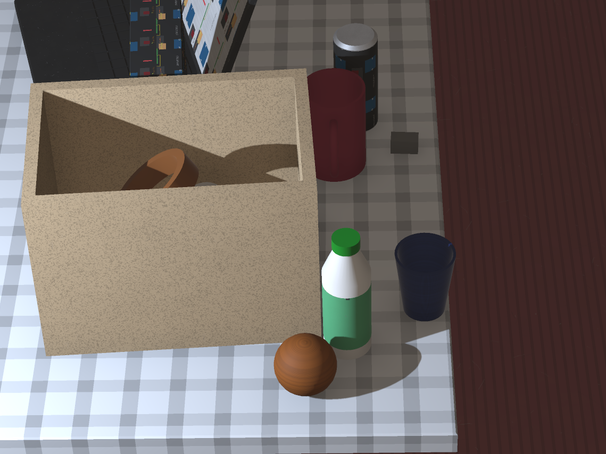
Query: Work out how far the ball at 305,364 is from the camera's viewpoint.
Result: 2.01 metres.
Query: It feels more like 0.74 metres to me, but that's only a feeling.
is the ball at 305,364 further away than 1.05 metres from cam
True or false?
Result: True.
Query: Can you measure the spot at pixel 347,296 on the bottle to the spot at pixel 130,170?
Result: 0.32 metres.
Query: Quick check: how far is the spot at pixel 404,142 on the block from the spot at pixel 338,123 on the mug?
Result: 0.12 metres.
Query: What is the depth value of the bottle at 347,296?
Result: 2.03 metres.
